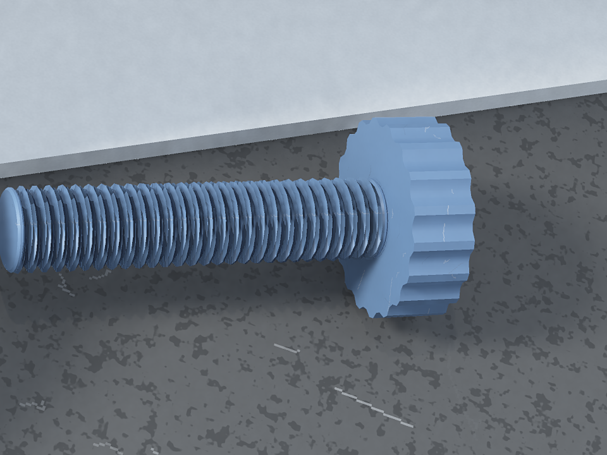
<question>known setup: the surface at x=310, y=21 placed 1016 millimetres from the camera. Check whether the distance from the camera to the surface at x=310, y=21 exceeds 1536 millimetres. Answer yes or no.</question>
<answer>No.</answer>
